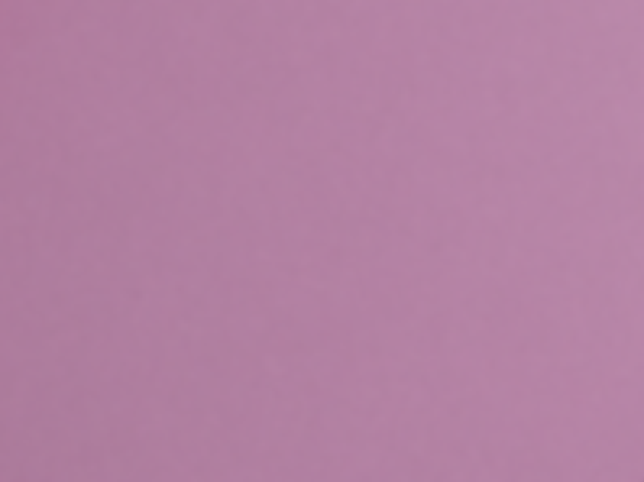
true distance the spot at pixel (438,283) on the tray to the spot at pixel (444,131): 3.2 cm.
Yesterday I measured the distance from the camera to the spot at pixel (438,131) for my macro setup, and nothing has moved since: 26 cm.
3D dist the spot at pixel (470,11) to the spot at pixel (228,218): 6.6 cm.
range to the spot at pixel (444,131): 26 cm.
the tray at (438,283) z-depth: 26.6 cm.
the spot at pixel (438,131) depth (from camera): 26 cm.
